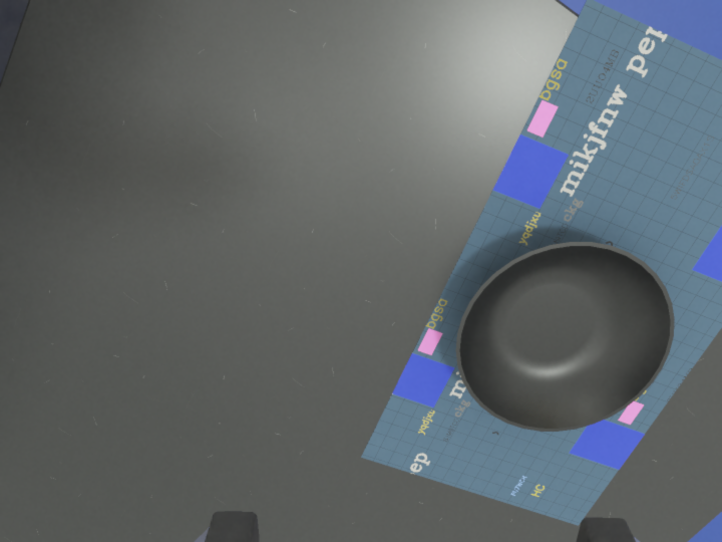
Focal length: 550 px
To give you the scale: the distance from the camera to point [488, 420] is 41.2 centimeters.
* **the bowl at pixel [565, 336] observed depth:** 38.1 centimeters
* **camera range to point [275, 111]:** 32.8 centimeters
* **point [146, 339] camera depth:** 38.7 centimeters
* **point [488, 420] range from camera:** 41.2 centimeters
